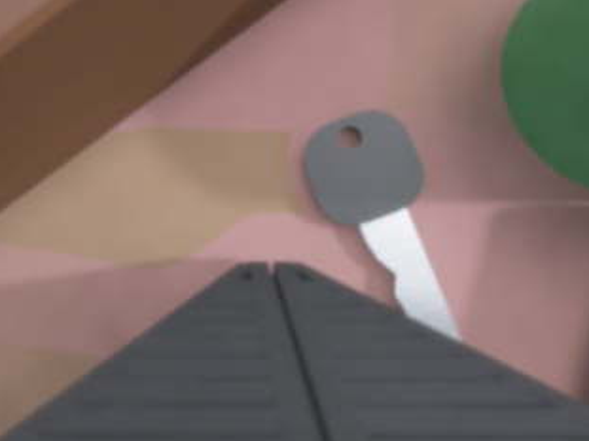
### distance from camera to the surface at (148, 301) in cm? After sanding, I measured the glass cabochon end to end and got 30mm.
around 9.1 cm

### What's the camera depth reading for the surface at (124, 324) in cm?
around 9.1 cm

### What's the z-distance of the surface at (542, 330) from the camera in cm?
around 9.3 cm

